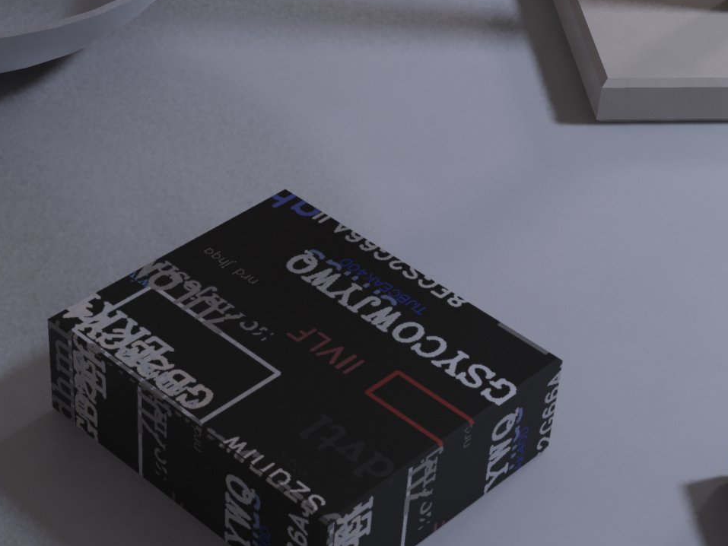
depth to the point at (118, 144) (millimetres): 533
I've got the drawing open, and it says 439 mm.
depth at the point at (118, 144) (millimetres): 439
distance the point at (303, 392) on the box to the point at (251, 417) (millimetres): 12
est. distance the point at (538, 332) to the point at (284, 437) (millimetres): 83
